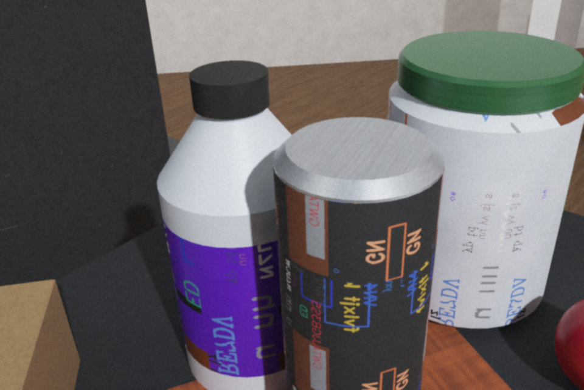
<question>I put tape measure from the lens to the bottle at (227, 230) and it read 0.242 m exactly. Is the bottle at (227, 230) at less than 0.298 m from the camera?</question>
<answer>Yes.</answer>
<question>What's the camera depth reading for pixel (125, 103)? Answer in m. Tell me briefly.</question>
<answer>That's 0.725 m.</answer>
